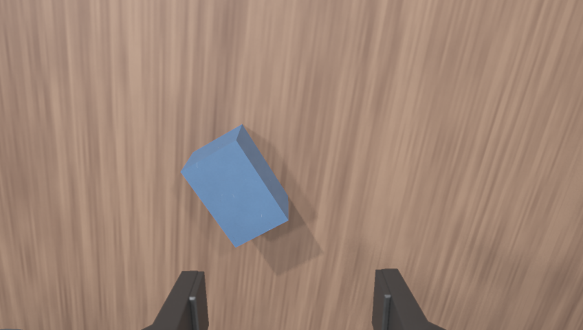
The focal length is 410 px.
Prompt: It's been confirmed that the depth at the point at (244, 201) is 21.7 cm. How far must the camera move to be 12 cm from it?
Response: 9.7 cm

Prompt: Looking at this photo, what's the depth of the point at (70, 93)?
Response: 22.6 cm

